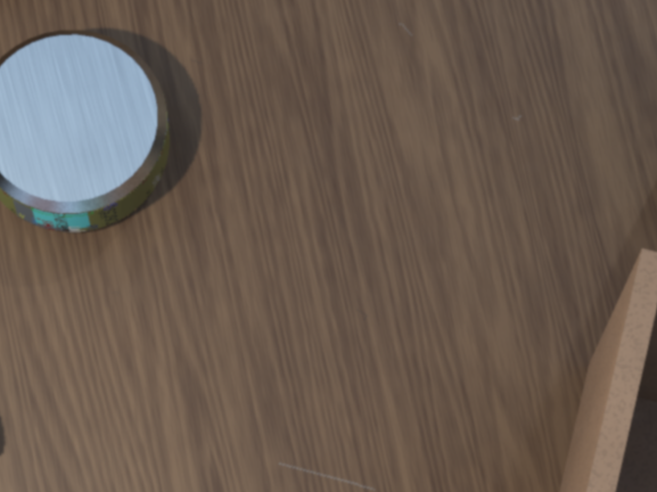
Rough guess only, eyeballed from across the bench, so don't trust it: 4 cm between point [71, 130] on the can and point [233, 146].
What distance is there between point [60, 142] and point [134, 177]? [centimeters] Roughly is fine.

Around 4 cm.

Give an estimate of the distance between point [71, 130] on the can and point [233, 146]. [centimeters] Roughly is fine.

Around 8 cm.

